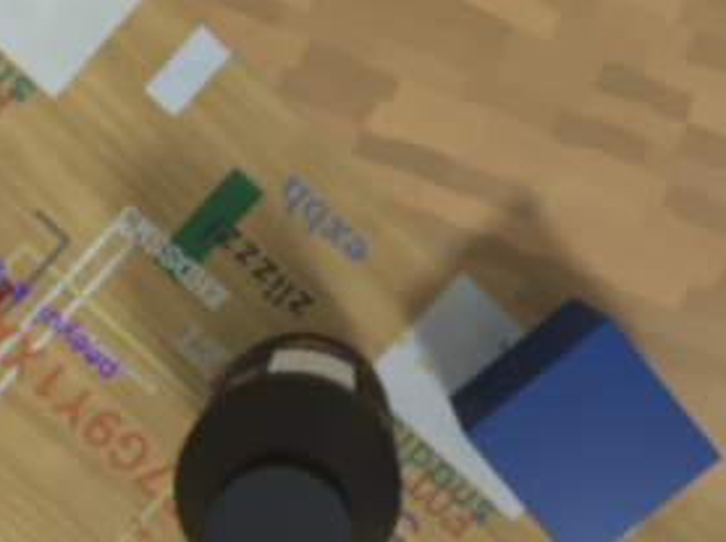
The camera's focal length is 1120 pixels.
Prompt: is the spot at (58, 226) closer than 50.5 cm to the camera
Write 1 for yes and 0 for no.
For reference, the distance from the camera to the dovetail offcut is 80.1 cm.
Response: 1.

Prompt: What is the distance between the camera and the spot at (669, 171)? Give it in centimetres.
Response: ~32.8 cm.

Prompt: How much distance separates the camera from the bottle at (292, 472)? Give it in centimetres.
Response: ~22.3 cm.

